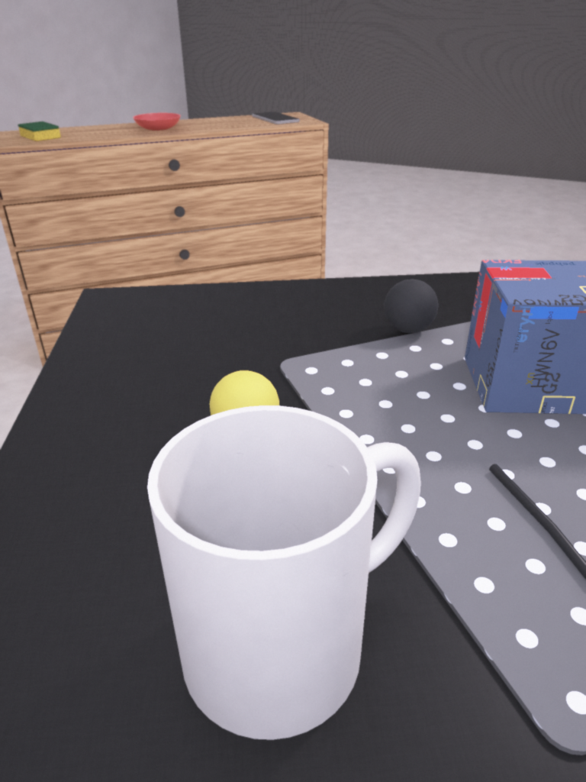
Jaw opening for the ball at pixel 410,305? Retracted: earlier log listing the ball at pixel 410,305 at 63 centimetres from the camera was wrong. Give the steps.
Distance ~ 46.1 cm
Edge pixels: (384, 306), (438, 306)
Apparent size = 438 - 384 = 54 px
Focal length ~ 590 px
Actual size = distance * apparent size / focal length = 46.1 * 54 / 590 = 4.2 cm
